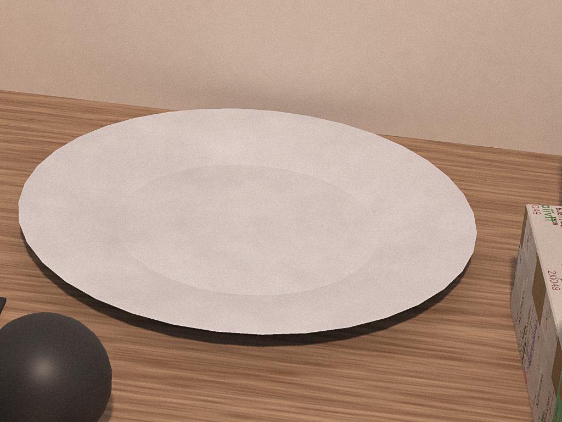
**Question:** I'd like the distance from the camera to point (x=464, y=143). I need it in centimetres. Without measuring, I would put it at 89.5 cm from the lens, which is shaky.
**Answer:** about 103.2 cm

